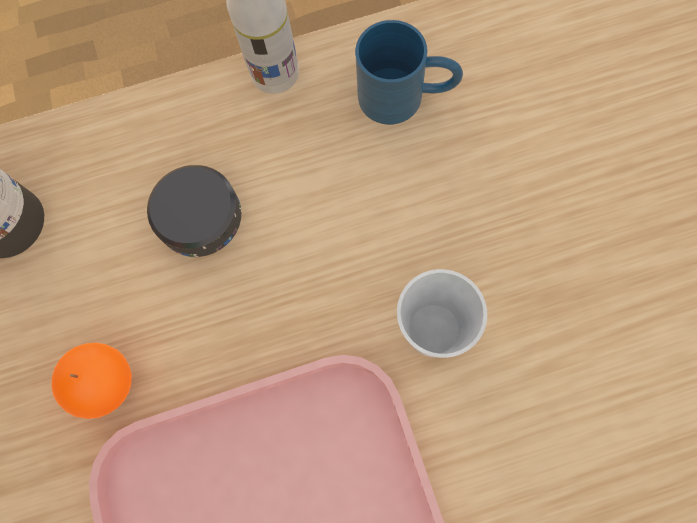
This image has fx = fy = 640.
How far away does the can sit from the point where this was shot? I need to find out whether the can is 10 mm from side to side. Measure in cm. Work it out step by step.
Physical size: about 8.8 cm
Endpoints: (162, 178), (227, 243)
Apparent size = sqrt((227 - 162)^2 + (243 - 178)^2) = 92 px
Distance = focal length * physical size / apparent size = 640 * 8.8 / 92 = 61.2 cm
